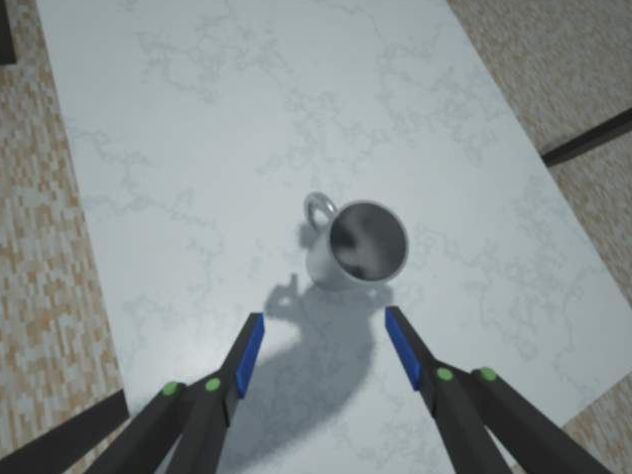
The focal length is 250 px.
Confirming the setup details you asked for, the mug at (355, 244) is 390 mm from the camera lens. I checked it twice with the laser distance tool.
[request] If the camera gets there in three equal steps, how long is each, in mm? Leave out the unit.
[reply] 130
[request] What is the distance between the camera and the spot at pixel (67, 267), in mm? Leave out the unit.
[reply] 1152
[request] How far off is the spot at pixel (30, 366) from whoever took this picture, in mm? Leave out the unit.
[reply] 1036
